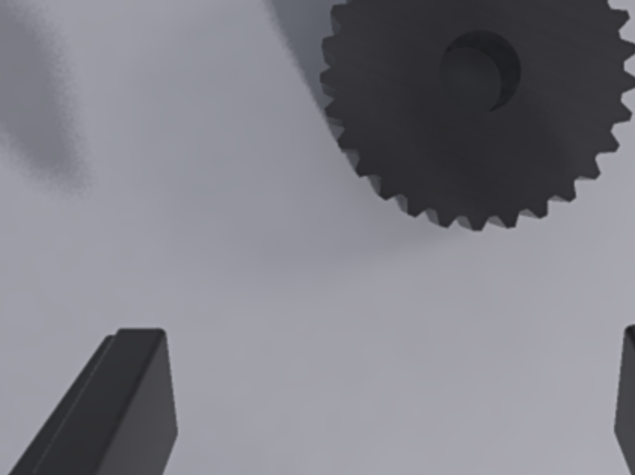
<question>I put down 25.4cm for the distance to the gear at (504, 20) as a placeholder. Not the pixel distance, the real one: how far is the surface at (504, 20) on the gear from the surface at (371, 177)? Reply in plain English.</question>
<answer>Straight-line distance, the surface at (504, 20) on the gear to the surface at (371, 177): 4.1cm.</answer>
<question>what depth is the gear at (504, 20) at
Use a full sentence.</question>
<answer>The gear at (504, 20) sits 15.5cm from the camera.</answer>
